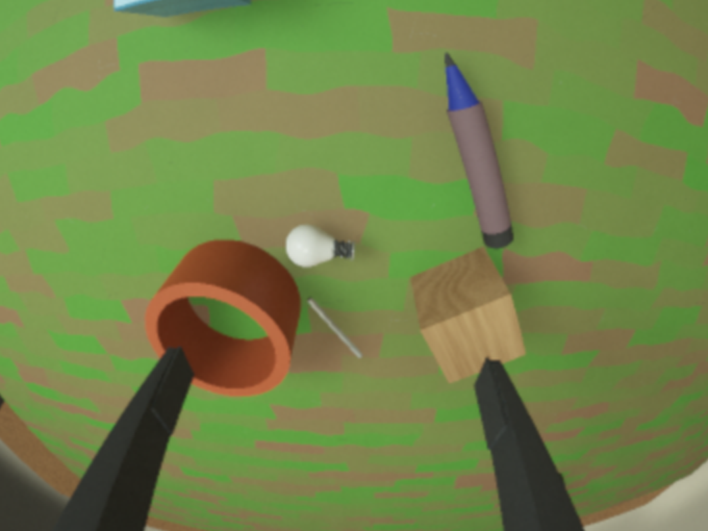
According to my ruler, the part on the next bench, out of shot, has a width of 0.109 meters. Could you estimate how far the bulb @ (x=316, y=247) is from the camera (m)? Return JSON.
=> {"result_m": 0.187}
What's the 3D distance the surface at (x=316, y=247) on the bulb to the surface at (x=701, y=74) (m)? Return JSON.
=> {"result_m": 0.287}
